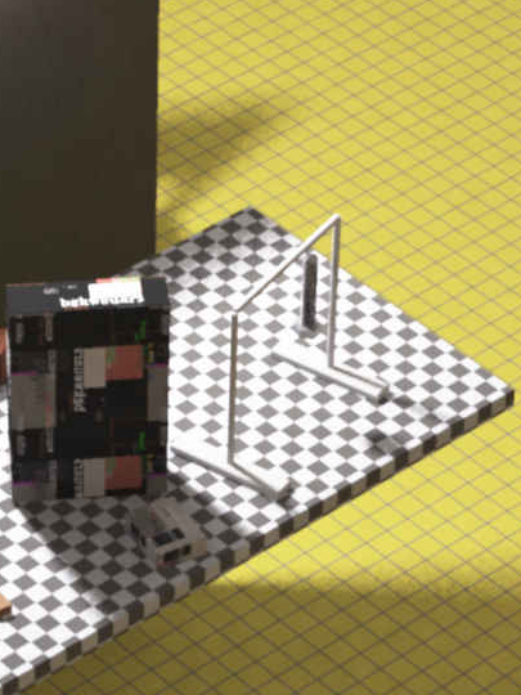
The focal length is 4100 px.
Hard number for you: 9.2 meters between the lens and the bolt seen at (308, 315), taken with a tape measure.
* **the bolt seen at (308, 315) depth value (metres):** 9.2
